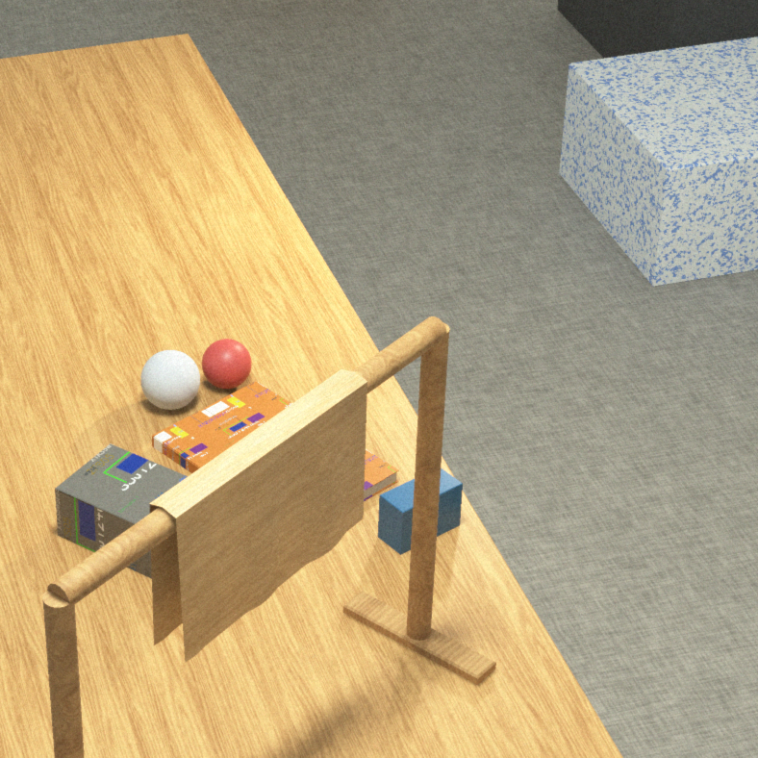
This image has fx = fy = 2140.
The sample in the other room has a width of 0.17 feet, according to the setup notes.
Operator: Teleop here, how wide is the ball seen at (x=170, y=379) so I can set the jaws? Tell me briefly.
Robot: I'd estimate 0.2 feet.
